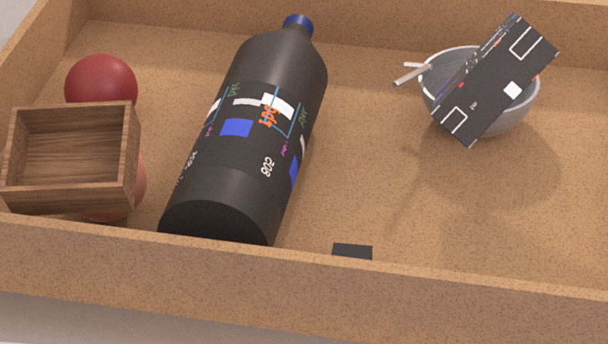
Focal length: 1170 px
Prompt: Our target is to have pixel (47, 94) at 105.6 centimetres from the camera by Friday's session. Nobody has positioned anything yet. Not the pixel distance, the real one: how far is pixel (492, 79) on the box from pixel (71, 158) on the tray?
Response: ~33.8 centimetres

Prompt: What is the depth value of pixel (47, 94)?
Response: Somewhere near 111.6 centimetres.

